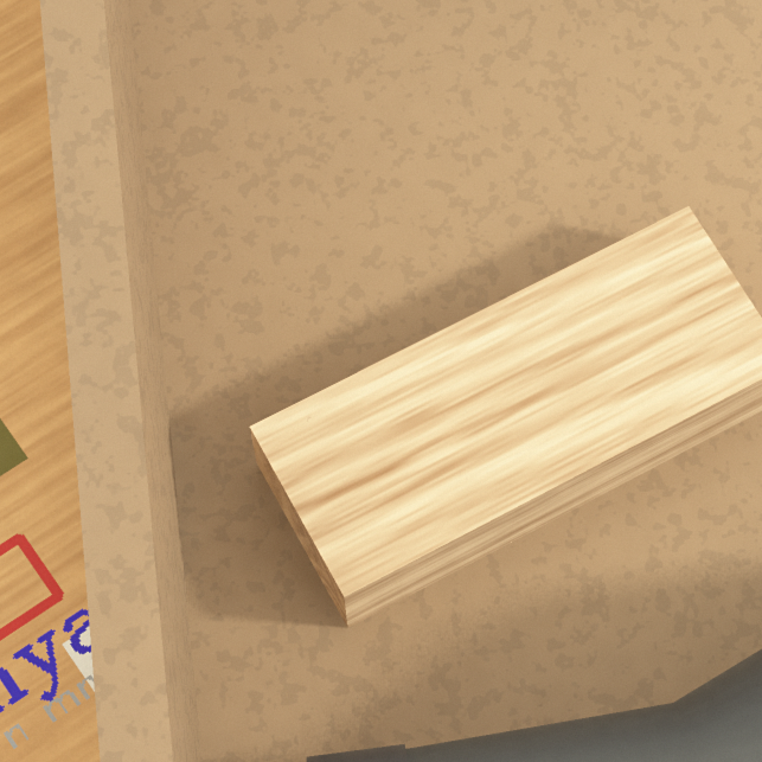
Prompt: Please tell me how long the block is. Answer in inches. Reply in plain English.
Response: Around 3.9 in, longest side.

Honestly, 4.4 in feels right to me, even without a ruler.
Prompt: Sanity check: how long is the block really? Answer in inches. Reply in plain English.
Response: I make the block about 3.9 in.

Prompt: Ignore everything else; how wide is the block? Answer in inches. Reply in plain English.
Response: Roughly 1.7 in.

